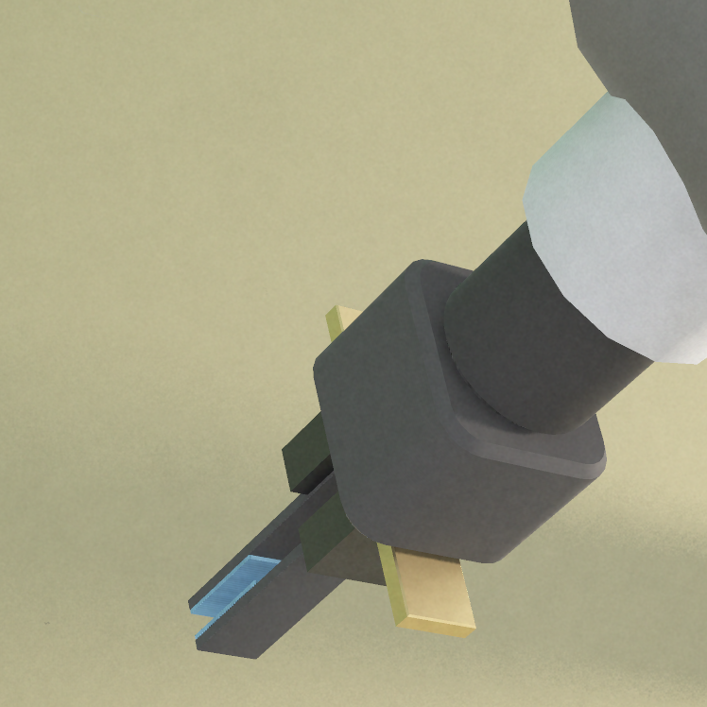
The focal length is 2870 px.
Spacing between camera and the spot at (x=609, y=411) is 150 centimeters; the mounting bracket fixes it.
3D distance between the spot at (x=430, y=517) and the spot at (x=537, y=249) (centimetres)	10.2
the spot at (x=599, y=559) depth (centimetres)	144.5
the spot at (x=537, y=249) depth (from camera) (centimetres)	81.9
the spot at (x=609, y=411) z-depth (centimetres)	150
